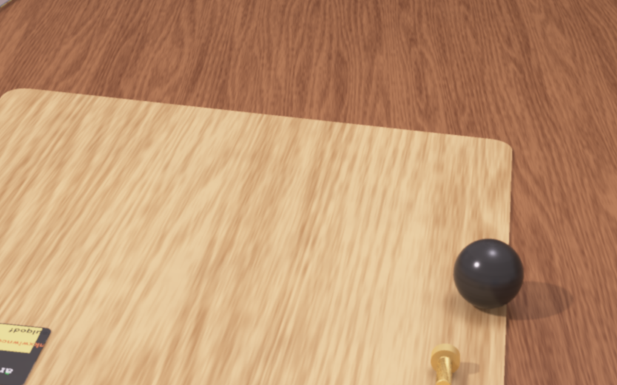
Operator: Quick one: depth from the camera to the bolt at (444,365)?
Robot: 661 millimeters.
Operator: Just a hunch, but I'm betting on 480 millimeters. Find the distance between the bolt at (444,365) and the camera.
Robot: 661 millimeters.
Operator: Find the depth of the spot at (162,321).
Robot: 704 millimeters.
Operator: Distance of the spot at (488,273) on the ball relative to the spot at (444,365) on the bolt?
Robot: 71 millimeters.
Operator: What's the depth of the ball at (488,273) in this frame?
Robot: 709 millimeters.
